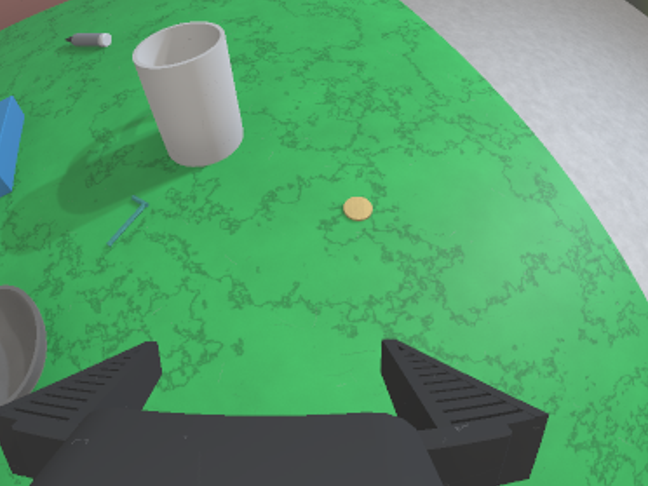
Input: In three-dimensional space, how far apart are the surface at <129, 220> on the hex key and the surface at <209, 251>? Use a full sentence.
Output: Taking depth into account, the surface at <129, 220> on the hex key and the surface at <209, 251> are 2.7 inches apart.
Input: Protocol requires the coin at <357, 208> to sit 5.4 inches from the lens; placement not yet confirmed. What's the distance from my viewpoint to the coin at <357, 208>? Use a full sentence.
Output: The z-distance from the camera to the coin at <357, 208> is 10.5 inches.
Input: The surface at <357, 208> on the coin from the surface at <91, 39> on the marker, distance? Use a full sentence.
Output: Measured in 3D, the distance from the surface at <357, 208> on the coin to the surface at <91, 39> on the marker is 16.8 inches.
